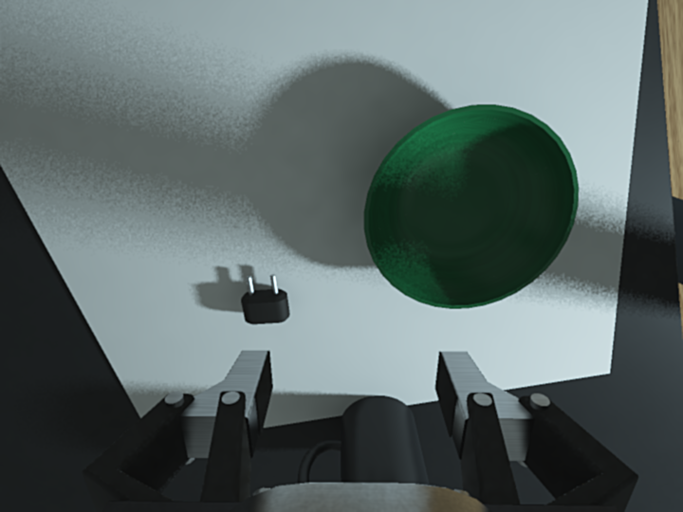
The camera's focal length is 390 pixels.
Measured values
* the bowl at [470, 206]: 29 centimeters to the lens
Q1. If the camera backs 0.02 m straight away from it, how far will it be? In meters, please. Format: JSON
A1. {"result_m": 0.31}

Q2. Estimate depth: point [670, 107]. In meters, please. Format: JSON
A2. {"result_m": 1.132}

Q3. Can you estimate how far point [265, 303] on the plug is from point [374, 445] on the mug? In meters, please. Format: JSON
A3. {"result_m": 0.146}

